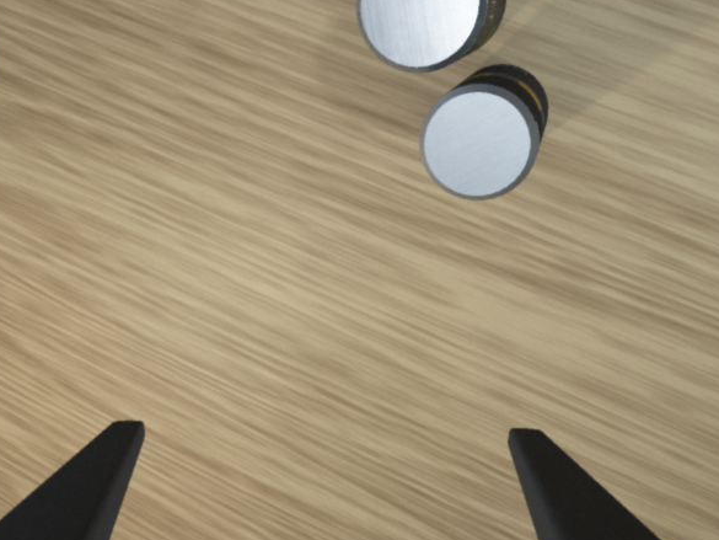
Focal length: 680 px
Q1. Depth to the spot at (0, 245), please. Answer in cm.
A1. about 68.2 centimeters

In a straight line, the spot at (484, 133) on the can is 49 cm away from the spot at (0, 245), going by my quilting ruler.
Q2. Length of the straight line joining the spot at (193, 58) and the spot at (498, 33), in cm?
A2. about 22.1 centimeters

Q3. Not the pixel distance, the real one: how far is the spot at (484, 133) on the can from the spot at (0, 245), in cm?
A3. 49 centimeters

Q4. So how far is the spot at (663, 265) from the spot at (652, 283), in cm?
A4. about 1.4 centimeters

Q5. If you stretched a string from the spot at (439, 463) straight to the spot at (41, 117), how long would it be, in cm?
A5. about 44.1 centimeters

